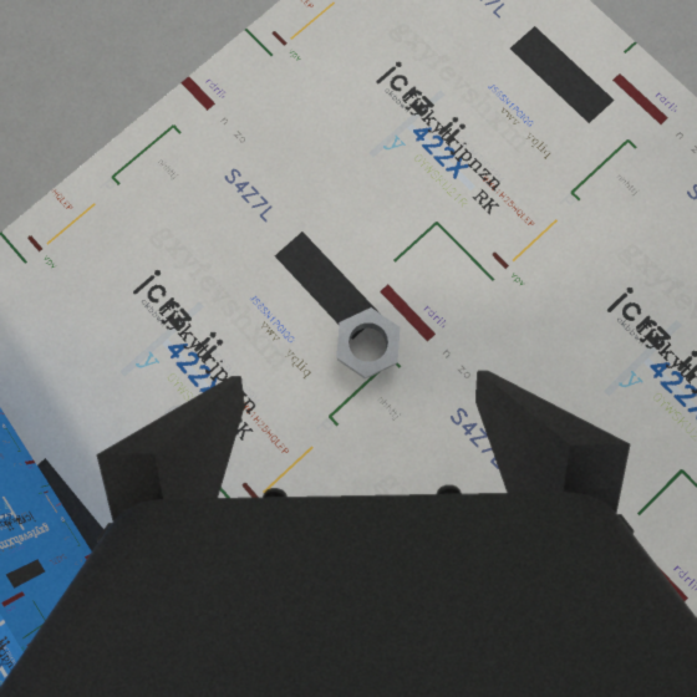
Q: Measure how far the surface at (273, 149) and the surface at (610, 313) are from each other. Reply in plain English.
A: The Euclidean distance from the surface at (273, 149) to the surface at (610, 313) measures 21.5 cm.
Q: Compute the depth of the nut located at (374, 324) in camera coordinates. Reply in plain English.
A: In camera coordinates, the nut located at (374, 324) has a depth of 25.8 cm.
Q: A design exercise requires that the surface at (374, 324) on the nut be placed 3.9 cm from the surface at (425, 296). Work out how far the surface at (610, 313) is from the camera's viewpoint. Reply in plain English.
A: Relative to the camera, the surface at (610, 313) sits at a depth of 27.3 cm.
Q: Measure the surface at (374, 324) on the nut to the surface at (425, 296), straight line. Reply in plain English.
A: The direct distance between the surface at (374, 324) on the nut and the surface at (425, 296) works out to 3.8 cm.
